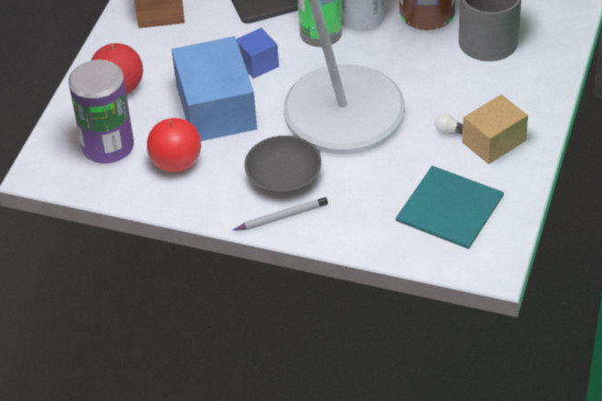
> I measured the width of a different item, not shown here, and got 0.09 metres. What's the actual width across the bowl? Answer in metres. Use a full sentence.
The bowl has a width of 0.09 metres.
